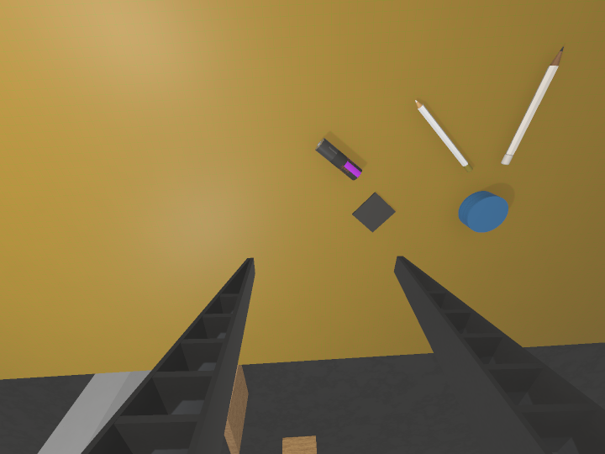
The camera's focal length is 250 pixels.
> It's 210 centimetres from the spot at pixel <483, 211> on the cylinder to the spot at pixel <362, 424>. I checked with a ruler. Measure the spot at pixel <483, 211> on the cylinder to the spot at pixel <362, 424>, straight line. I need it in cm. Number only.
210
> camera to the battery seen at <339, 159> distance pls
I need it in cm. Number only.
28
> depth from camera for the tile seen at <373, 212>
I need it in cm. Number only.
33
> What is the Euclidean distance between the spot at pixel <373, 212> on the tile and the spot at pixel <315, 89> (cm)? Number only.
16
